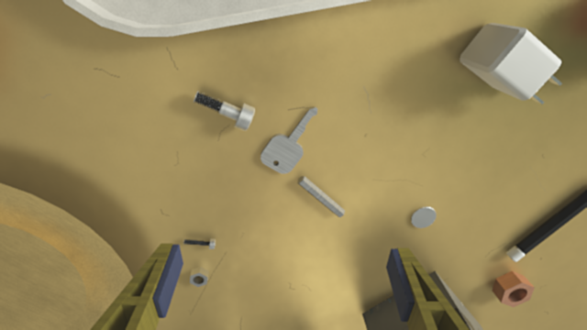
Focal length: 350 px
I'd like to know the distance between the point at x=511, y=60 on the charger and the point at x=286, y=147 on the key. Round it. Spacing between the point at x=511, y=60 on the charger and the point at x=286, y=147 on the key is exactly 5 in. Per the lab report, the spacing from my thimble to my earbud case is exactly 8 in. 5 in
